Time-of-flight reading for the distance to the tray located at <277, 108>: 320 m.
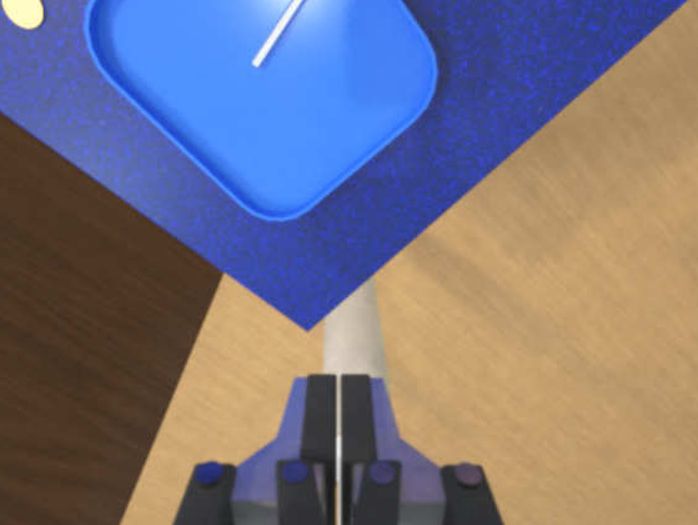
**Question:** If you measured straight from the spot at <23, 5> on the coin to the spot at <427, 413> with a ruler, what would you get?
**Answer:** Around 1644 millimeters.

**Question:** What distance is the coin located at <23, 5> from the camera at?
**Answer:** Around 288 millimeters.

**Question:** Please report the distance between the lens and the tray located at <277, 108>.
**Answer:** 320 m can't be right. It looks like about 324 millimeters.

